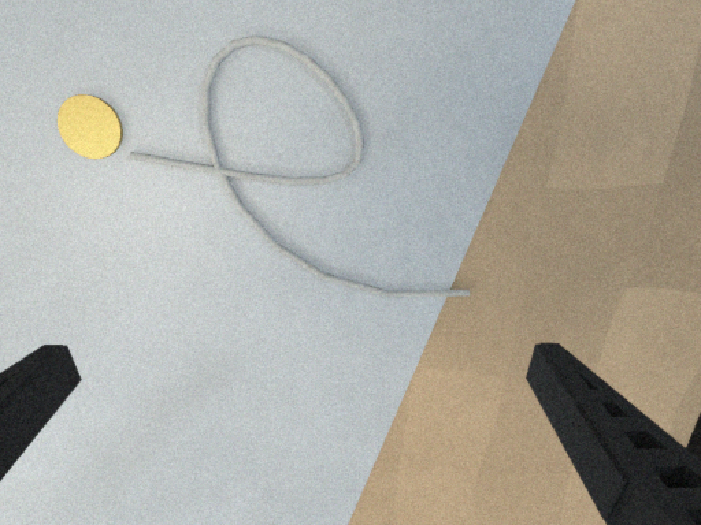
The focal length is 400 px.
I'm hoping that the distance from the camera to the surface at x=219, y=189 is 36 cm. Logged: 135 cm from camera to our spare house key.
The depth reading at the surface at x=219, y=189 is 17 cm.
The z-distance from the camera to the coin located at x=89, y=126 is 16 cm.
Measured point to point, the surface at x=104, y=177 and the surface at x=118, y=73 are 4 cm apart.
